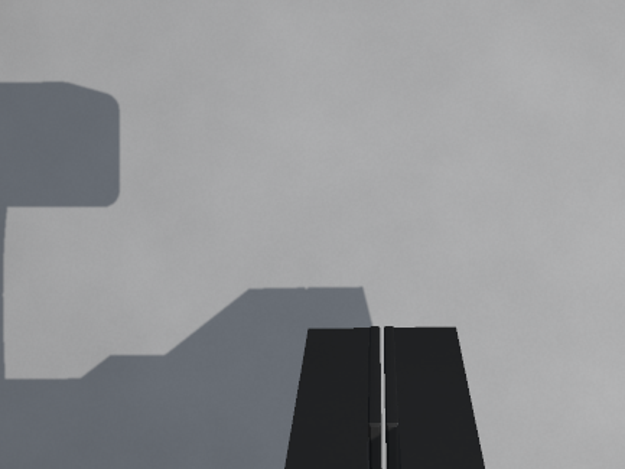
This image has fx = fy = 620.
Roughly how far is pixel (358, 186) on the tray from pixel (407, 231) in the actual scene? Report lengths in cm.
1.9
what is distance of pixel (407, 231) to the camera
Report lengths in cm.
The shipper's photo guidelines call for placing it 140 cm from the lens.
17.9
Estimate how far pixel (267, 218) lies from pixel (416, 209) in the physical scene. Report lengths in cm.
4.3
